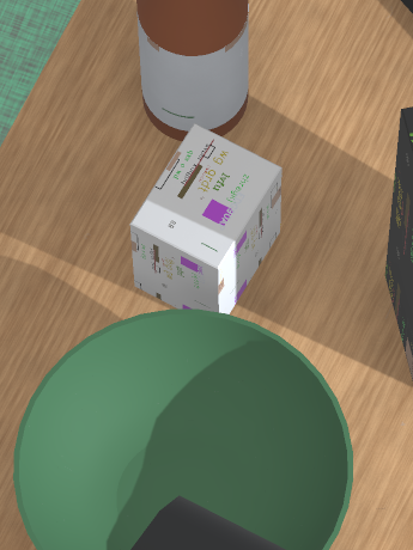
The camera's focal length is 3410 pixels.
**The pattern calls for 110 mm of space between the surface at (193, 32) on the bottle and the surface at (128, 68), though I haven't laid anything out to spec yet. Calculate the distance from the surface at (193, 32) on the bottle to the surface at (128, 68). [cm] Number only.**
14

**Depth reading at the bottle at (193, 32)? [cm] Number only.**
181

